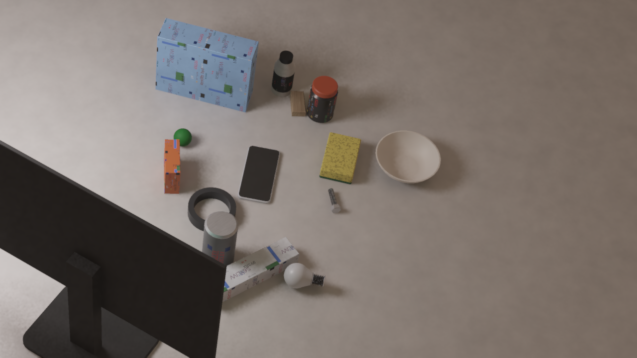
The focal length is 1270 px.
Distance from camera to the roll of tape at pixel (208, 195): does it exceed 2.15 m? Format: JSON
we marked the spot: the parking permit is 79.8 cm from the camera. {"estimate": true}
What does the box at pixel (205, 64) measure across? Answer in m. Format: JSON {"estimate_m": 0.22}
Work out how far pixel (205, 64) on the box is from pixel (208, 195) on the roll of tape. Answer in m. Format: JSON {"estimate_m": 0.29}
